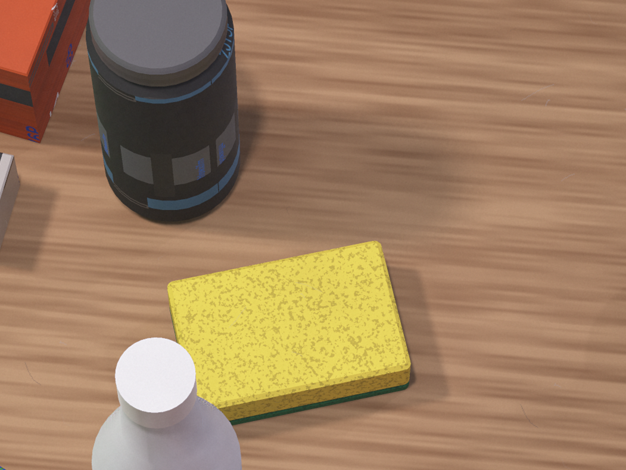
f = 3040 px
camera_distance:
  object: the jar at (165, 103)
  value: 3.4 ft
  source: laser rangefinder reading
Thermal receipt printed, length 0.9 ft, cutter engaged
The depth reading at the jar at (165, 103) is 3.4 ft.
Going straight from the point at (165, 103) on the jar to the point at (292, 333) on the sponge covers 0.3 ft.
